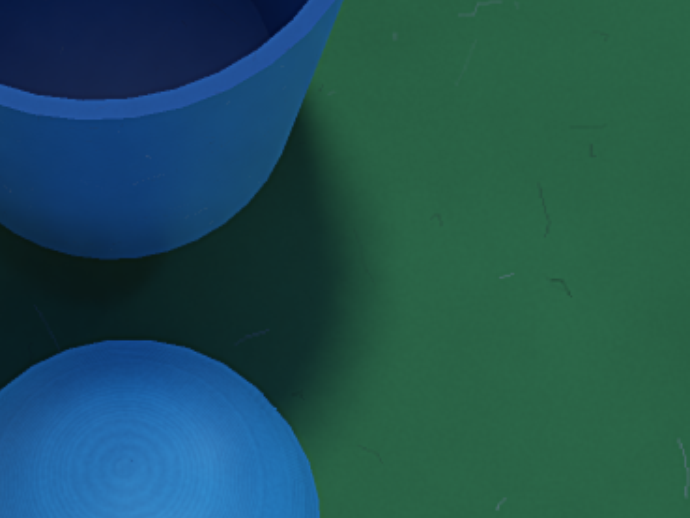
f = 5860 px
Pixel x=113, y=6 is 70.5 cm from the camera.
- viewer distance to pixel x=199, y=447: 64.4 cm
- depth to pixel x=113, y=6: 70.5 cm
